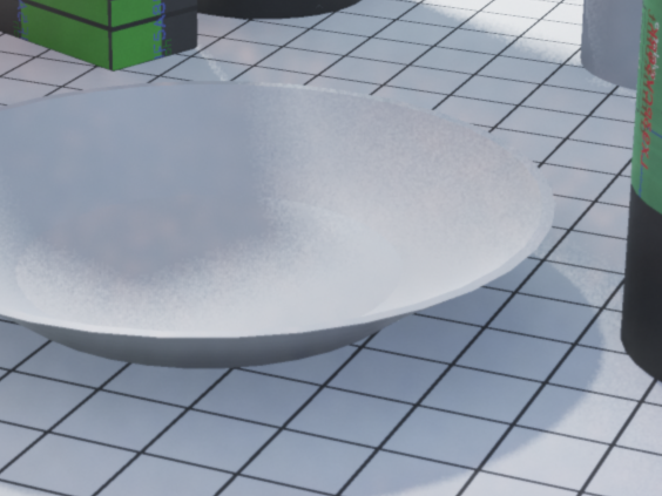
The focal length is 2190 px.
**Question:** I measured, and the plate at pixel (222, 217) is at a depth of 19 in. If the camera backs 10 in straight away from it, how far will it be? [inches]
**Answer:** 29 in

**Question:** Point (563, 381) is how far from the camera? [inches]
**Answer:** 16 in

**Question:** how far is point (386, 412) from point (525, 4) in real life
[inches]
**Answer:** 11 in

